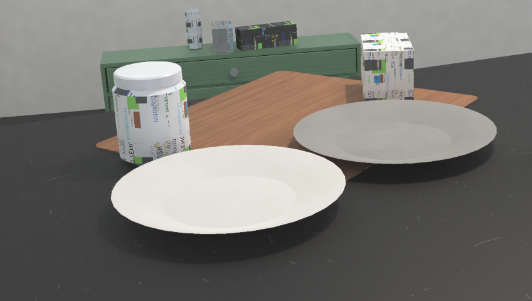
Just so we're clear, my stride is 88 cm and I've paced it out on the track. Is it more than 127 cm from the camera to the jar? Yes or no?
no
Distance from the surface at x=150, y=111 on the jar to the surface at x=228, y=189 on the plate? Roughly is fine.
14 cm
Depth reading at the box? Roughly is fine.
117 cm
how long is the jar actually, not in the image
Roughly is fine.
12 cm
